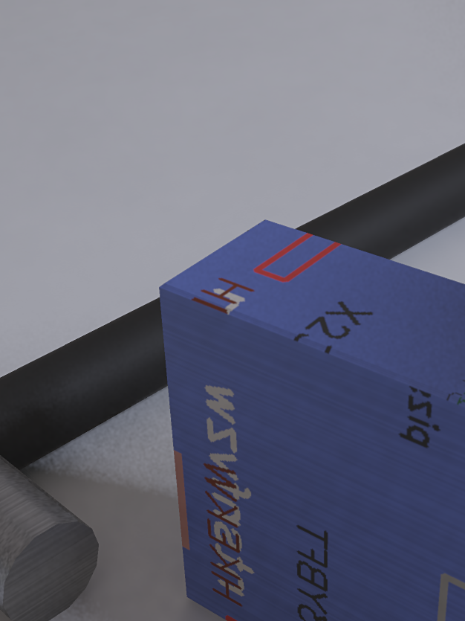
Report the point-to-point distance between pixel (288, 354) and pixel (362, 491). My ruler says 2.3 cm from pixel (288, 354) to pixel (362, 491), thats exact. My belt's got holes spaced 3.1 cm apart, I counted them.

You said it's 2.3 cm.

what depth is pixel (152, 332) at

The camera is 24.7 cm from pixel (152, 332).

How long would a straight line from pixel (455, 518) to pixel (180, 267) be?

I get 17.1 cm.

